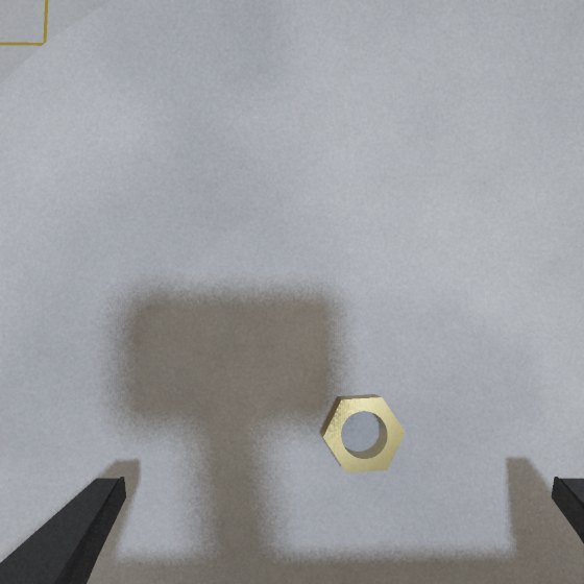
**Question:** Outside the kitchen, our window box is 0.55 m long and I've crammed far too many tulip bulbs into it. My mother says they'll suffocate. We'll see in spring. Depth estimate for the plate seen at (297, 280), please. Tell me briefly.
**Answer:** Depth: 0.128 m.

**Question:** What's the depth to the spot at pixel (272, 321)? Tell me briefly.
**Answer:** The spot at pixel (272, 321) sits about 0.127 m away.

